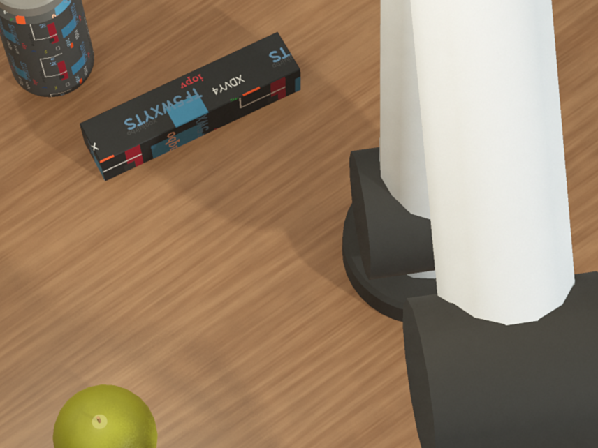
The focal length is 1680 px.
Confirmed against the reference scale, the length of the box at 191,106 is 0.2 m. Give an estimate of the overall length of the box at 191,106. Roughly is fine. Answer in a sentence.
Along its longest axis, the box at 191,106 measures 0.2 m.
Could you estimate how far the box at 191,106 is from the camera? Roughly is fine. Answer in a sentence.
The camera is separated from the box at 191,106 by 1.5 m.
